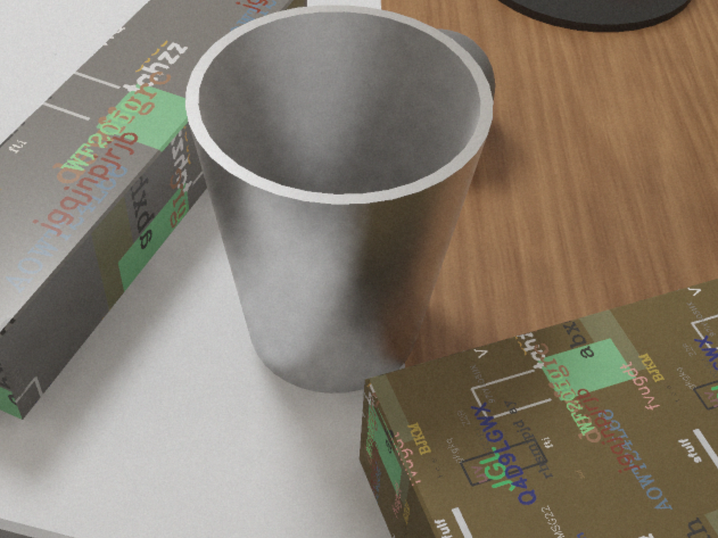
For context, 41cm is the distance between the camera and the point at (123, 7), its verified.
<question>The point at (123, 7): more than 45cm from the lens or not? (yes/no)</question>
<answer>no</answer>
